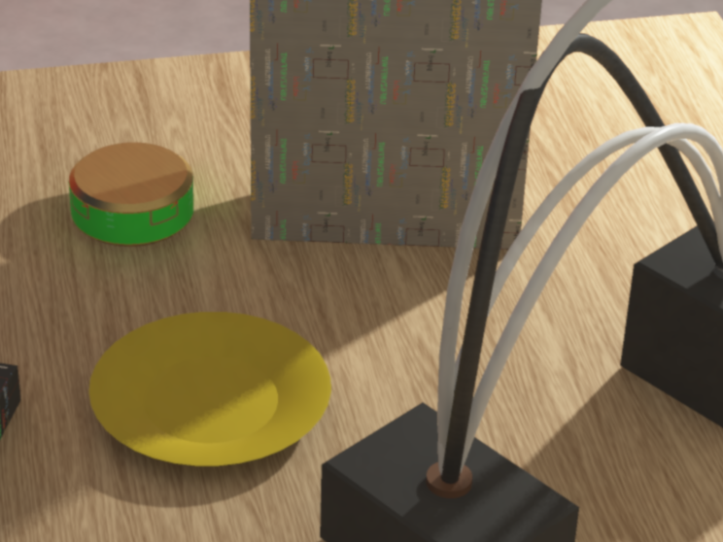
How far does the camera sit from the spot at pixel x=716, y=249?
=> 1187 millimeters
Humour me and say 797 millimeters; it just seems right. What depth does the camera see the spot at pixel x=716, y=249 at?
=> 1187 millimeters
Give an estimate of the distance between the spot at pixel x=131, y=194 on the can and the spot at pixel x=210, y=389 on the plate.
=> 180 millimeters
